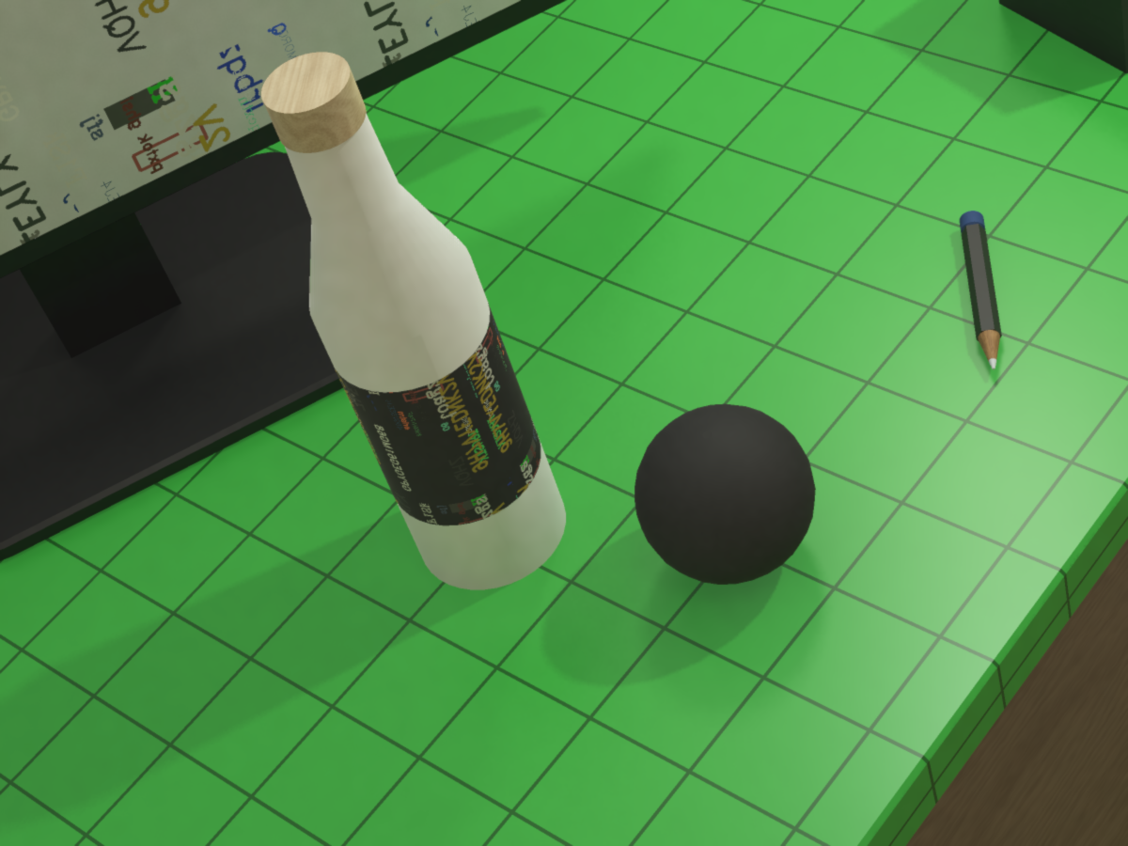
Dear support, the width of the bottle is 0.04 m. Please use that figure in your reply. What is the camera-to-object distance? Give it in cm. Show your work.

Physical span: about 4.0 cm (as stated)
Edges: (329, 354), (480, 285)
Span in the image = sqrt((480 - 329)^2 + (354 - 285)^2) = 166 px
Focal length: about 2190 px
Distance = focal length * physical span / span in the image = 2190 * 4.0 / 166 = 52.8 cm
